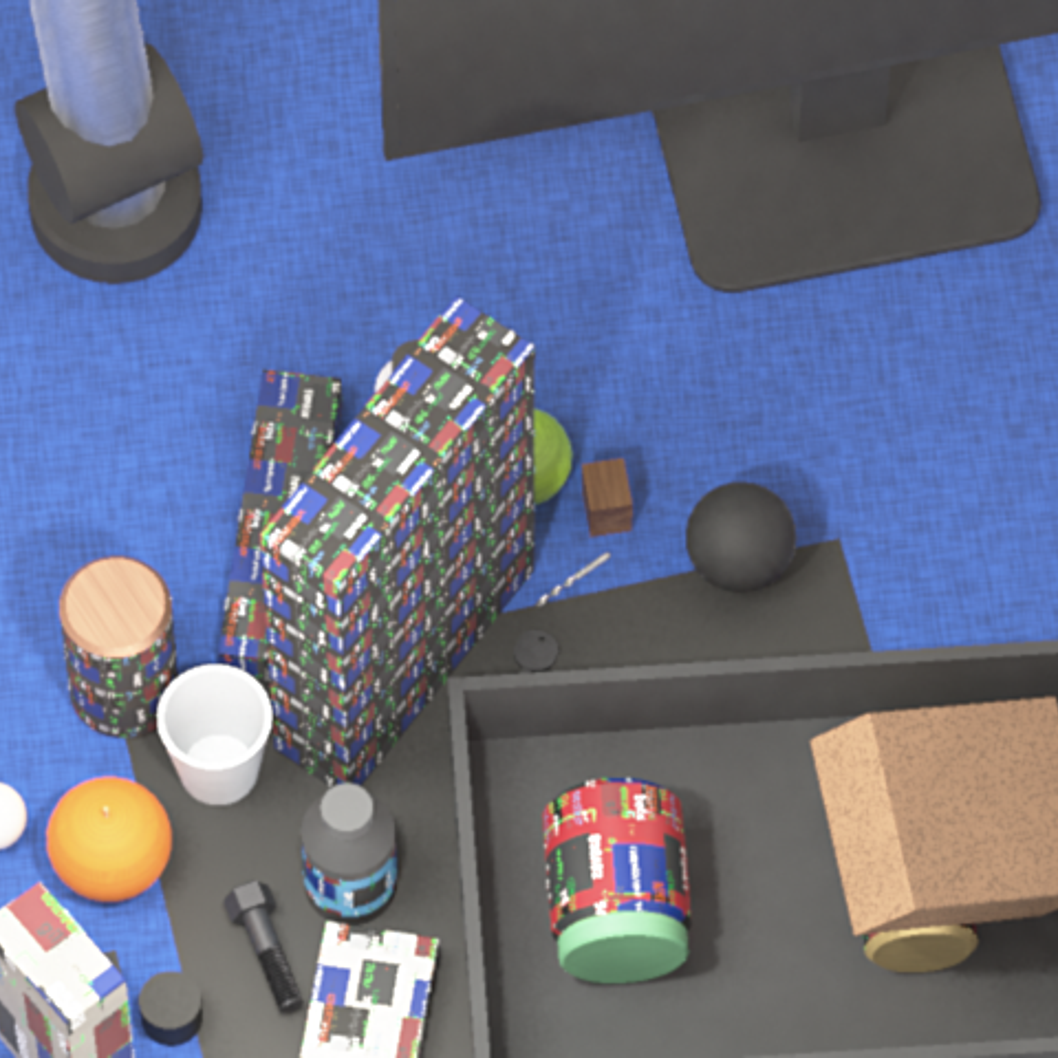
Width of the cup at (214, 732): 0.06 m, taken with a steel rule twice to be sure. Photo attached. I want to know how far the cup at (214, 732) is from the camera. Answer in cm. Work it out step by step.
Physical span ≈ 6.0 cm (given)
Endpoints: (162, 735), (265, 735)
Span in the image = 265 - 162 = 103 px
Focal length ≈ 8140 px
Depth = focal length × physical span / span in the image = 8140 × 6.0 / 103 = 474.2 cm
